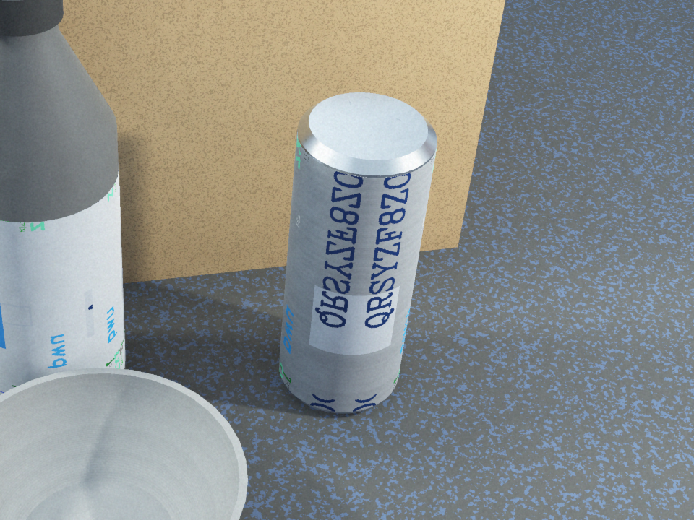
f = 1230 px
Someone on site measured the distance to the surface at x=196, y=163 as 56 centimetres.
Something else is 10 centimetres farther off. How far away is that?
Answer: 66 centimetres.
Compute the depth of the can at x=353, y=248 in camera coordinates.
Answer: 47.7 centimetres.
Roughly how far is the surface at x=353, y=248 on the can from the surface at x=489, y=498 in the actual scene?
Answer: 12.4 centimetres.
